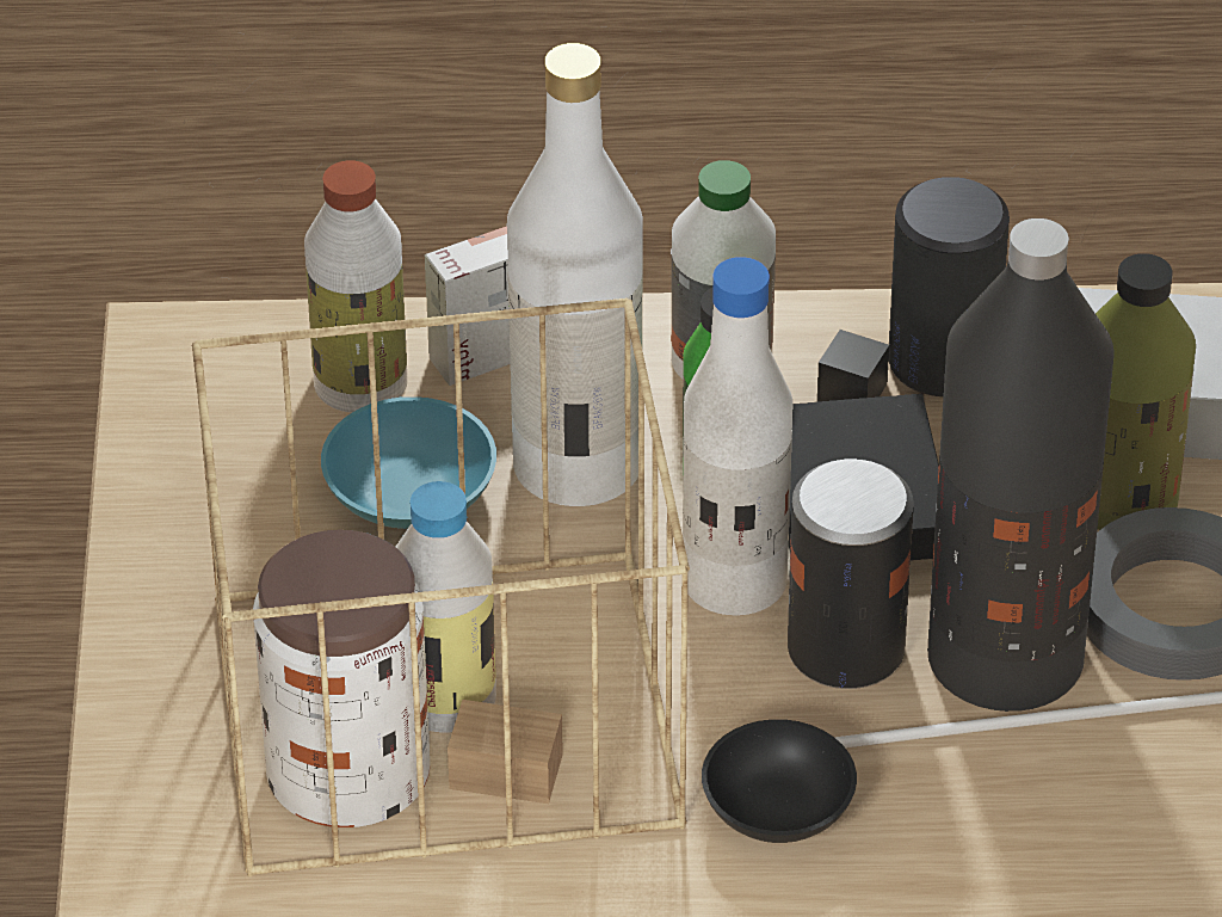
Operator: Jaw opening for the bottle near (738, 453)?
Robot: About 0.06 metres.
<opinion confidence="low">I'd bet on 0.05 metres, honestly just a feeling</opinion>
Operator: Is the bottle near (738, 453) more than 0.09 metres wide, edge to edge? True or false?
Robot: false
